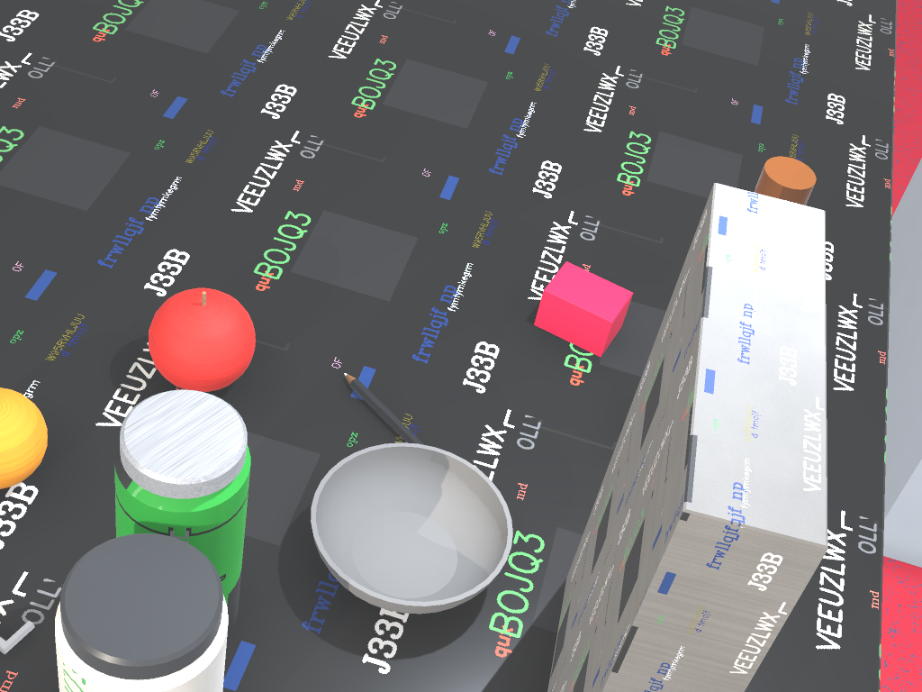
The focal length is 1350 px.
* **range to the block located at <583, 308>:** 95 cm
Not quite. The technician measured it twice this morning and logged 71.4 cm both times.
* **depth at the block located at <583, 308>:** 71.4 cm
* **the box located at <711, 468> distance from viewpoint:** 36.5 cm
